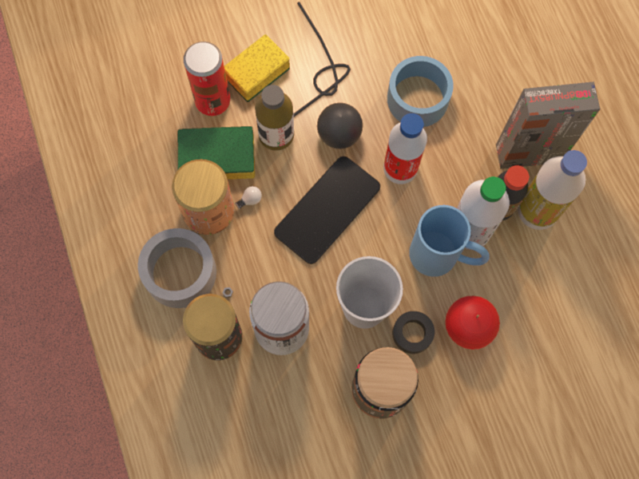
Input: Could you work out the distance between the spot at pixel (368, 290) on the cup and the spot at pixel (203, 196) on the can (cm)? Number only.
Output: 26.6
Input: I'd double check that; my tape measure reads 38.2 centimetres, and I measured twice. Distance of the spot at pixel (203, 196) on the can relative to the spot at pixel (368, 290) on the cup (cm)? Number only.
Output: 38.2
